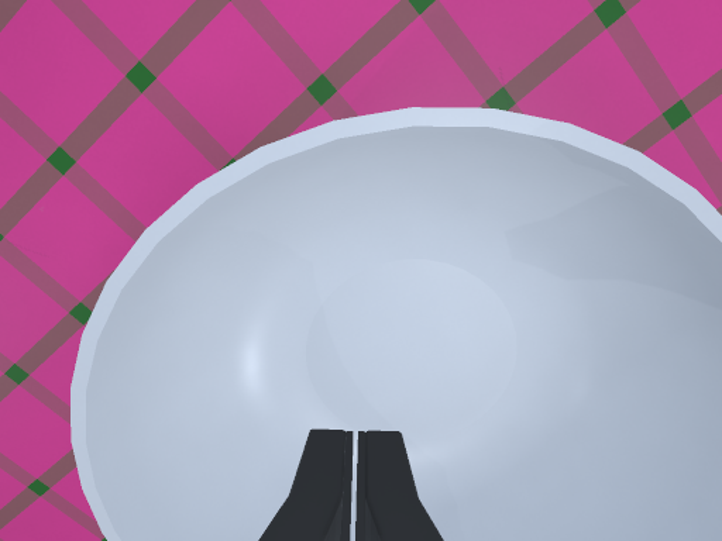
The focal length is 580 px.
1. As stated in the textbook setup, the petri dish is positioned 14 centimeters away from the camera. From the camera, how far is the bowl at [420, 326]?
roughly 16 centimeters
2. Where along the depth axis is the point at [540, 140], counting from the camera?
roughly 10 centimeters
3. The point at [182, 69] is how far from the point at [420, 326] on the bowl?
roughly 9 centimeters
